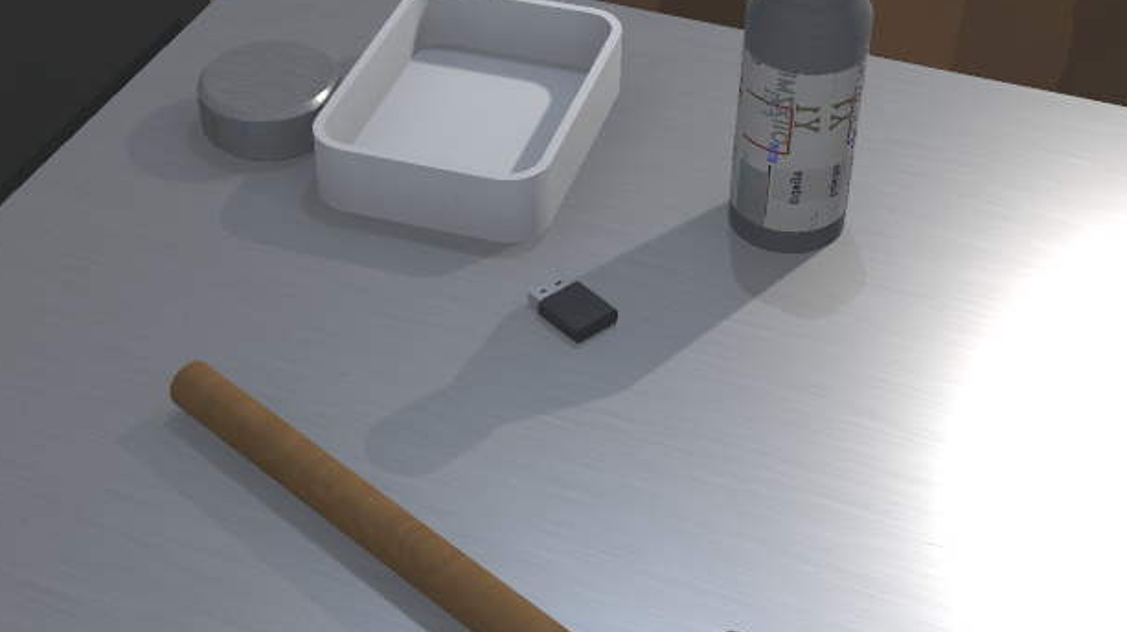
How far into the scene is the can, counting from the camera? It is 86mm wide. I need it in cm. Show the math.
True span ≈ 8.6 cm, as given
Endpoints: (199, 101), (328, 101)
Span in the image = 328 - 199 = 129 px
Focal length ≈ 1830 px
Depth = focal length * true span / span in the image = 1830 * 8.6 / 129 = 122.0 cm
